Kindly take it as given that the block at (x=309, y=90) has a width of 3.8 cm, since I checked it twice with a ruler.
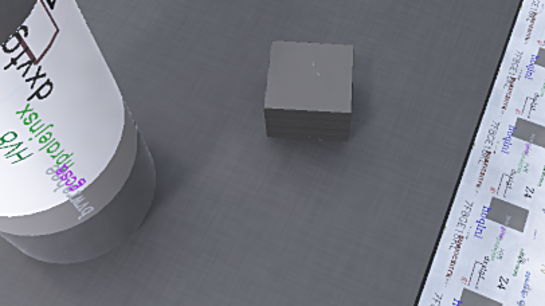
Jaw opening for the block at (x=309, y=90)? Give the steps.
True size = 3.8 cm (as stated)
Answer: 3.8 cm
